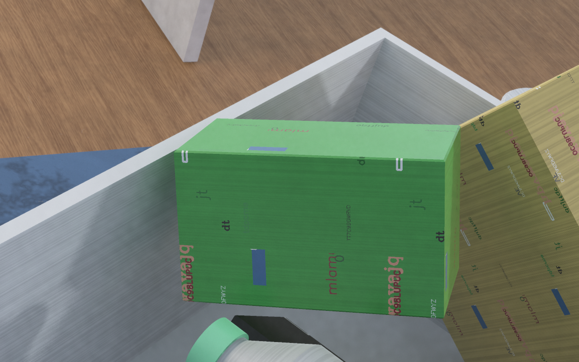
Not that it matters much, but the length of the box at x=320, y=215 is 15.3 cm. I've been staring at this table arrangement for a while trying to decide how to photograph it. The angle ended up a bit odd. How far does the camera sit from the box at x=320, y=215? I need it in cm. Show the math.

True size ≈ 15.3 cm, as given
Edge pixels: (177, 214), (459, 222)
Size in the image = √((459 - 177)² + (222 - 214)²) = 282 px
Focal length ≈ 1170 px
Distance = focal length · true size / size in the image = 1170 · 15.3 / 282 = 63.5 cm
